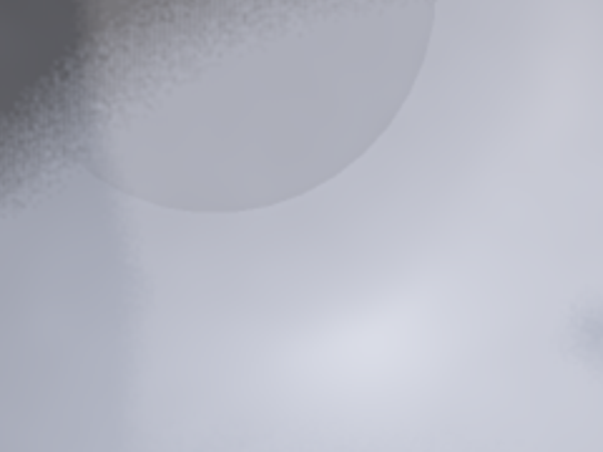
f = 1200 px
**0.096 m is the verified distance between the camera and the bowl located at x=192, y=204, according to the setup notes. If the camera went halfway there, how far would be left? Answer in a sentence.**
Going by the figure you gave, it's 0.048 m.

